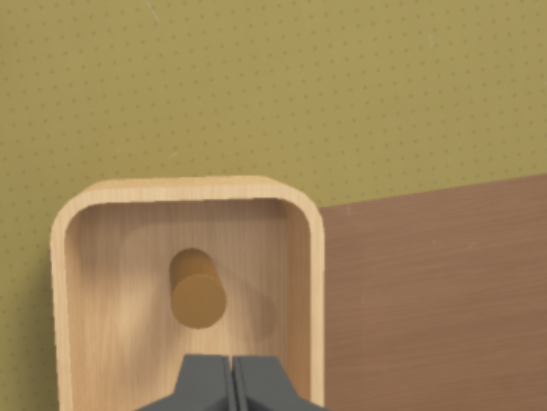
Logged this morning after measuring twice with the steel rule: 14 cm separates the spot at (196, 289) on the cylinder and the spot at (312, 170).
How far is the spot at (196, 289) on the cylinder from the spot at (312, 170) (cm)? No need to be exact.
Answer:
14
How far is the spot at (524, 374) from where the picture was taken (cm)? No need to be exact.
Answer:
49
